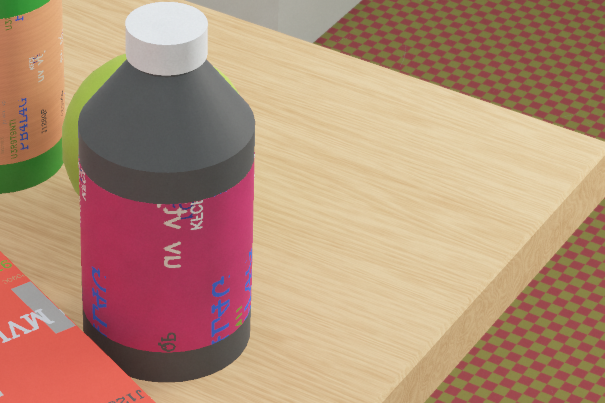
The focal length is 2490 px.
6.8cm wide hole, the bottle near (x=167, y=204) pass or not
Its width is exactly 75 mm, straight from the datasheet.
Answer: No
